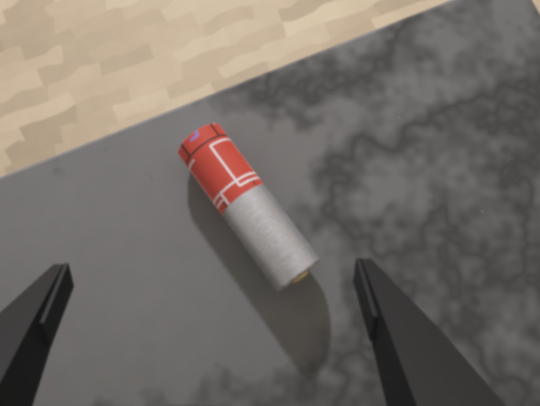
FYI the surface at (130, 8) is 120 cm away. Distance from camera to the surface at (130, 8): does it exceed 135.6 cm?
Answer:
no
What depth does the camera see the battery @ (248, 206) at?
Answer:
20.7 cm
